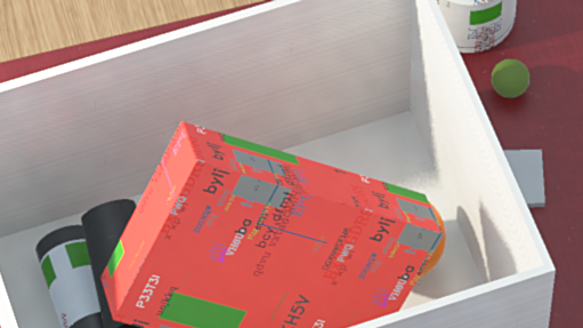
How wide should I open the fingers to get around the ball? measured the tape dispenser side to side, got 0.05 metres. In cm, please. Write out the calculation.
Depth ≈ 229.0 cm
Opposite edges: (492, 78), (528, 78)
Apparent size = 528 - 492 = 36 px
Focal length ≈ 2650 px
Physical size = depth · apparent size / focal length = 229.0 · 36 / 2650 = 3.1 cm
